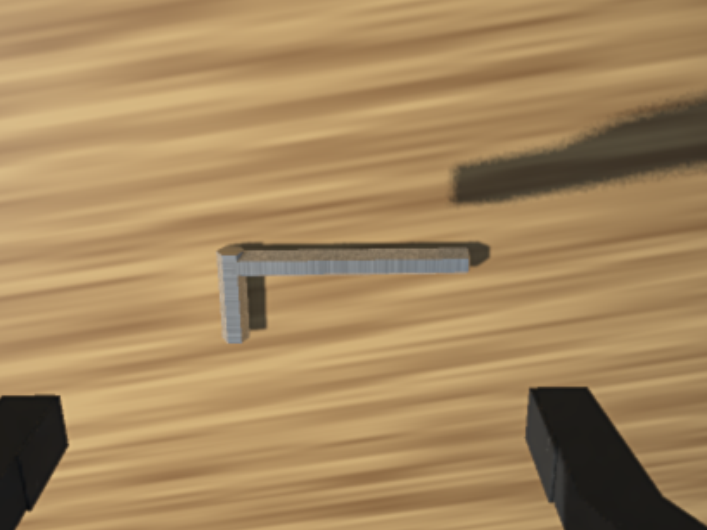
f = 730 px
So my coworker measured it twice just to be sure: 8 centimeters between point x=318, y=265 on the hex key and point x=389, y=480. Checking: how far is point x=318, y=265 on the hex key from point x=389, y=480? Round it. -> 8 centimeters.
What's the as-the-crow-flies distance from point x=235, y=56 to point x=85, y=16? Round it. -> ~4 centimeters.
